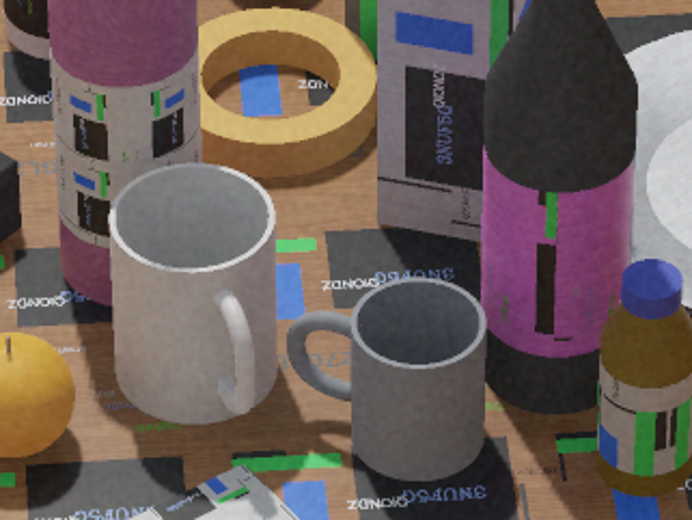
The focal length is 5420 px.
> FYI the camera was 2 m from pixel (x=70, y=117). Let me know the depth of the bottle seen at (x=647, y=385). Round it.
Depth: 1.9 m.
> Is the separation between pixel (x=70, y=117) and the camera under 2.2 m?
Yes.
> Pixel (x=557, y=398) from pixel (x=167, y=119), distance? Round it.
0.2 m
